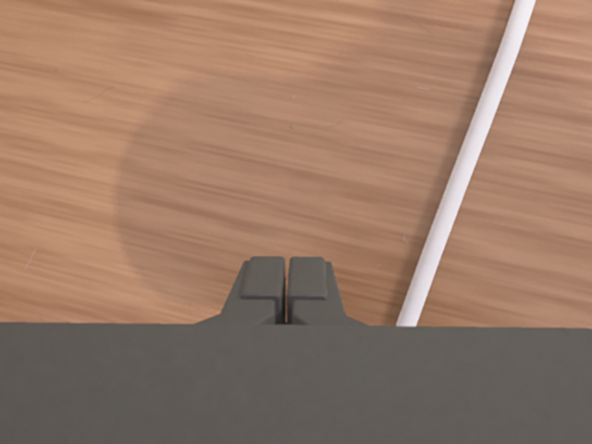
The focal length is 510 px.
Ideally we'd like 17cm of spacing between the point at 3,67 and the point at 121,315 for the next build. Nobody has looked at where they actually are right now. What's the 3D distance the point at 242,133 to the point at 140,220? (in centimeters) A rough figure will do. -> 5cm
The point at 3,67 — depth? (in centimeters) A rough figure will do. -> 18cm
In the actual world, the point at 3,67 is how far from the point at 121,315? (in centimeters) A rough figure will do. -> 10cm
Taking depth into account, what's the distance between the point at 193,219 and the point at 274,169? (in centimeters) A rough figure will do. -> 3cm
